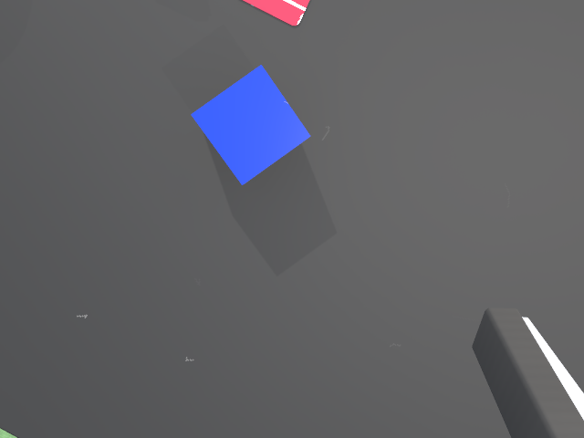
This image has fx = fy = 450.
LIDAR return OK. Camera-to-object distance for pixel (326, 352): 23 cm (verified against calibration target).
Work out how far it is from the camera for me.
23 cm
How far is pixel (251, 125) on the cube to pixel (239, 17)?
6.5 cm
